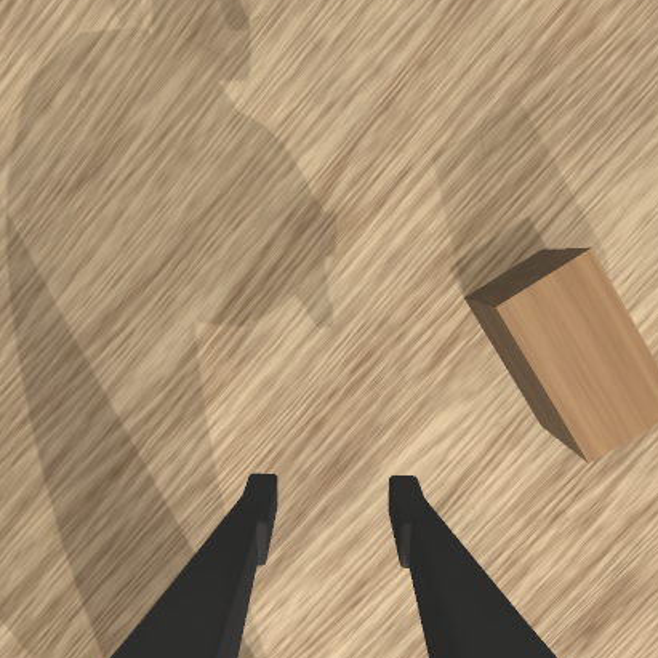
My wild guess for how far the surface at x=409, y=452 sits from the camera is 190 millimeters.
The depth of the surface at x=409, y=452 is 242 millimeters.
